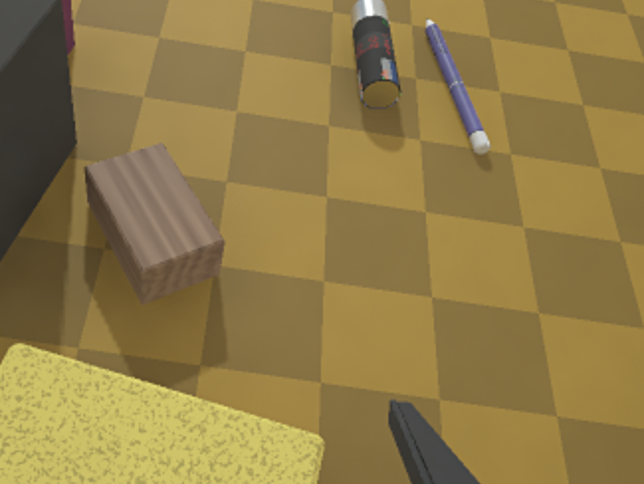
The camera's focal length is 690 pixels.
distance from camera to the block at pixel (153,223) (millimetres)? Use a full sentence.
The range from the camera to the block at pixel (153,223) is 273 millimeters.
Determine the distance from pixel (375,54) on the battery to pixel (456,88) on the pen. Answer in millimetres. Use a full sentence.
The direct distance between pixel (375,54) on the battery and pixel (456,88) on the pen works out to 51 millimeters.
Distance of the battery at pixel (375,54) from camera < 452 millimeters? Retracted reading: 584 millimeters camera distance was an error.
Yes
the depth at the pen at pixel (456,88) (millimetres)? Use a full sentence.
The pen at pixel (456,88) has a depth from the camera of 392 millimeters.
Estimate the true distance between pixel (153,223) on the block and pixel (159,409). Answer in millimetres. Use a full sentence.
A straight line from pixel (153,223) on the block to pixel (159,409) would be 85 millimeters long.
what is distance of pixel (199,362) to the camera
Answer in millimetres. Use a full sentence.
The distance between the lens and pixel (199,362) is 270 millimeters.
